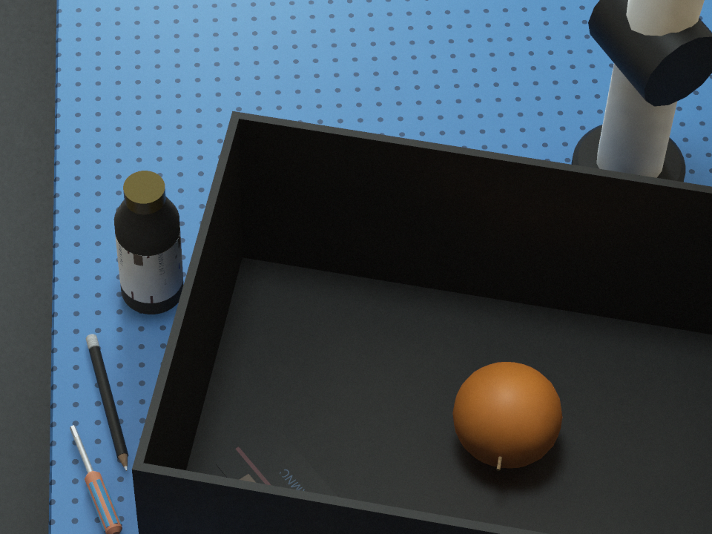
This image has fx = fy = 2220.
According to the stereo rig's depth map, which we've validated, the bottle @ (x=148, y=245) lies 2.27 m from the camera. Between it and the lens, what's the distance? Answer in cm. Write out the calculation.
Distance = 227.0 cm (given)
So the depth is 227.0 cm.
